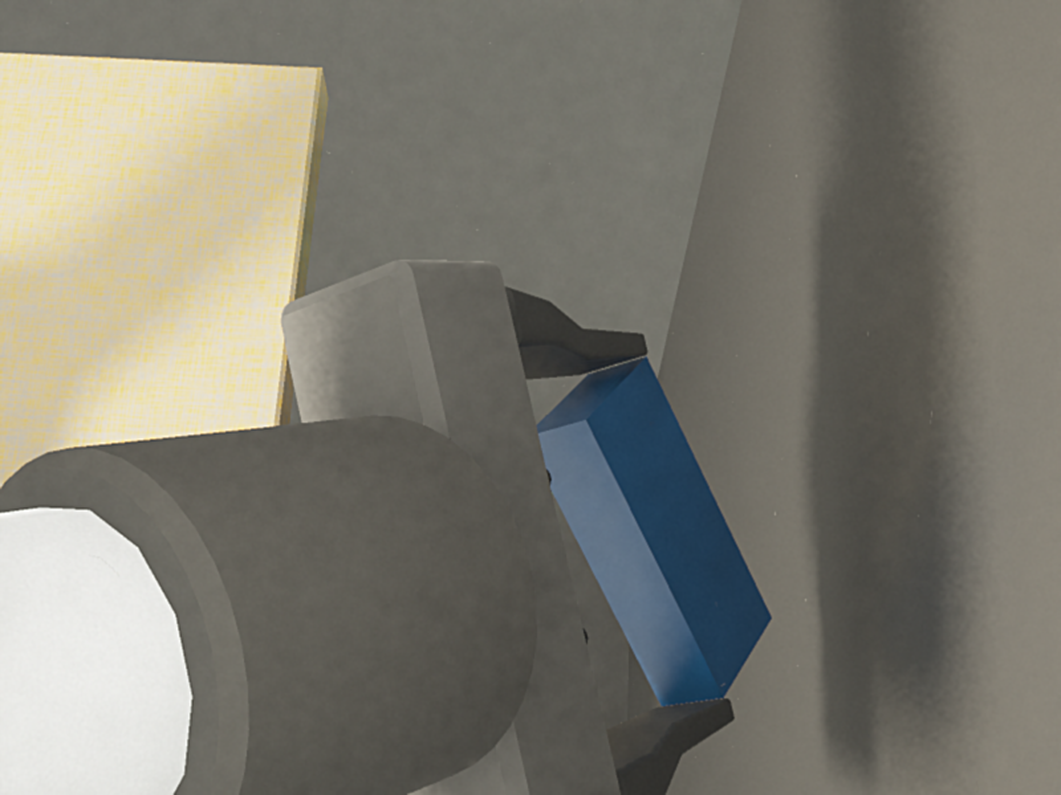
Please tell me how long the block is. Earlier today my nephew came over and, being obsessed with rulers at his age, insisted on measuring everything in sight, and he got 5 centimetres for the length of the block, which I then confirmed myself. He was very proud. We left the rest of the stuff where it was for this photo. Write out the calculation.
Physical span ≈ 5.0 cm (as stated)
No estimate is needed, so the answer is 5.0 cm.
